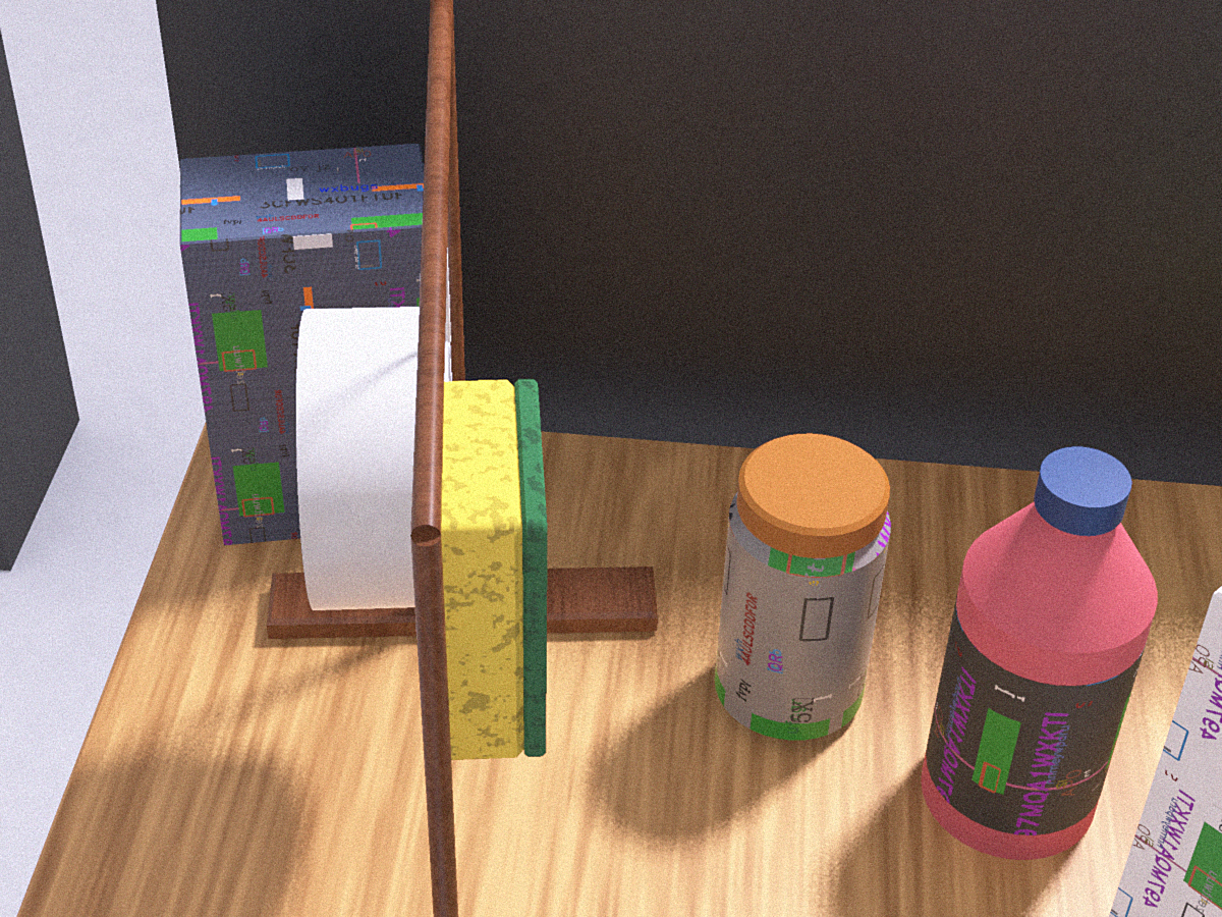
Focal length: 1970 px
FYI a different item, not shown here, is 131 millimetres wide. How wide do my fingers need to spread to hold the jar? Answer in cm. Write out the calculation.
Depth ≈ 73.8 cm
Endpoints: (723, 579), (879, 594)
Size in the image = √((879 − 723)² + (594 − 579)²) = 157 px
Physical size = depth × size in the image / focal length = 73.8 × 157 / 1970 = 5.9 cm
